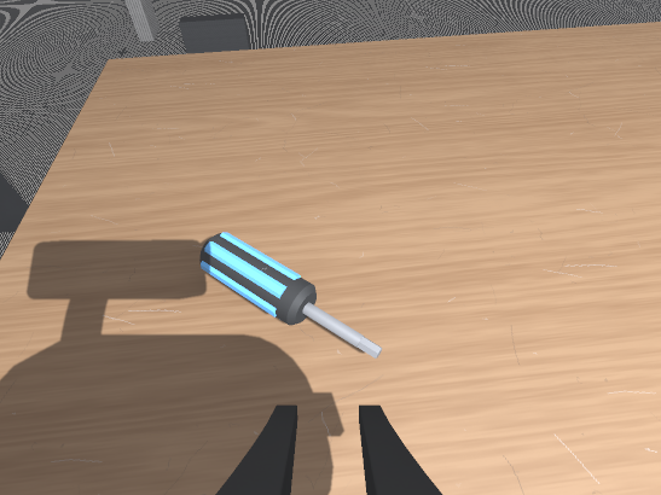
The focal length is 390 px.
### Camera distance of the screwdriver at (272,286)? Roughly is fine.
roughly 19 cm

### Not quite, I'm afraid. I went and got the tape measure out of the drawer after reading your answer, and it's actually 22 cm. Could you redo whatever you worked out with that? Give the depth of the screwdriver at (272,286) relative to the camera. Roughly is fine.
22 cm

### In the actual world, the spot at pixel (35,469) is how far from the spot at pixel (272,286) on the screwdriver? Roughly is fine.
roughly 14 cm

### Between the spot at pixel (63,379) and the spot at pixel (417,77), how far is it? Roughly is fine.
roughly 41 cm

